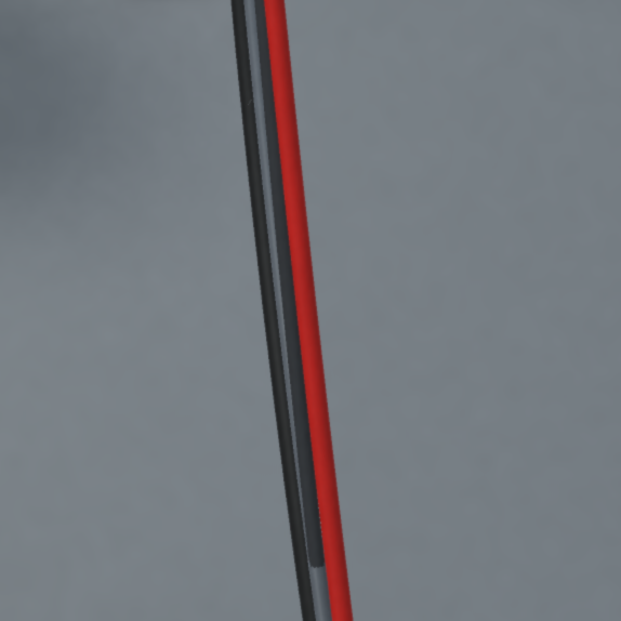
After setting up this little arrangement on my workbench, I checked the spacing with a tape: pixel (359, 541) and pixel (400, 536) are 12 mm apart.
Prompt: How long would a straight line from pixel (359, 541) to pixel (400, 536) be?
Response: 12 mm

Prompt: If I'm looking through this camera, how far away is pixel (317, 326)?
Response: ~346 mm

